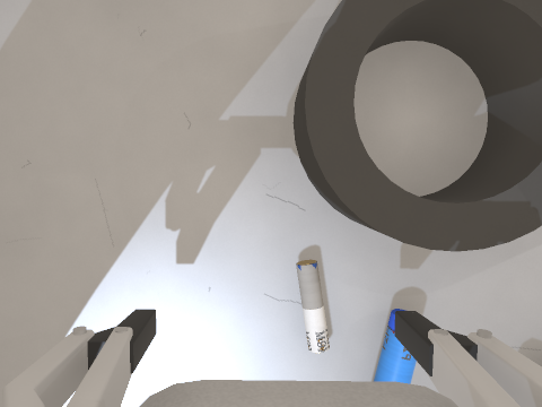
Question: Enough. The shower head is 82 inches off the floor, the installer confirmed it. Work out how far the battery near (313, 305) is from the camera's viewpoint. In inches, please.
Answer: Around 7.4 inches

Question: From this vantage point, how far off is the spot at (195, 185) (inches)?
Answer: Around 7.6 inches

